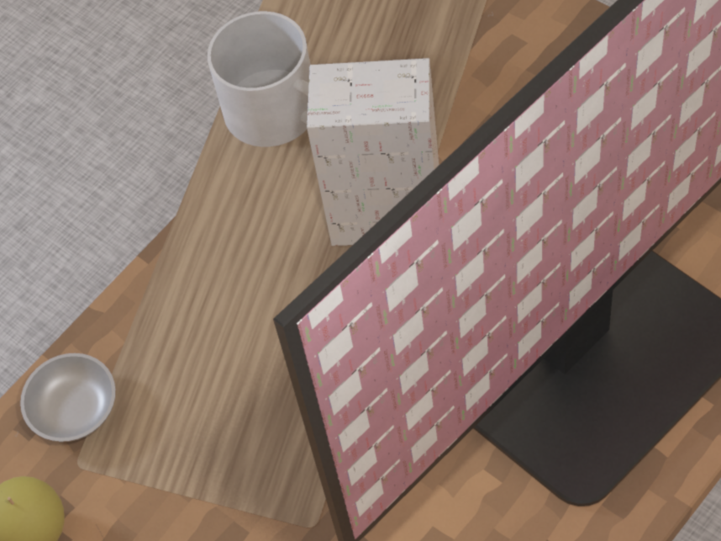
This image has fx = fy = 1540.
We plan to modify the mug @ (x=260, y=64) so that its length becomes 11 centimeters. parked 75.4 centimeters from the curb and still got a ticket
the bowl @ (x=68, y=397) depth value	133.2 centimeters
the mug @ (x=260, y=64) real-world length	12.2 centimeters
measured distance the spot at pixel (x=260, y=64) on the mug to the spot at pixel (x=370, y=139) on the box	27.1 centimeters
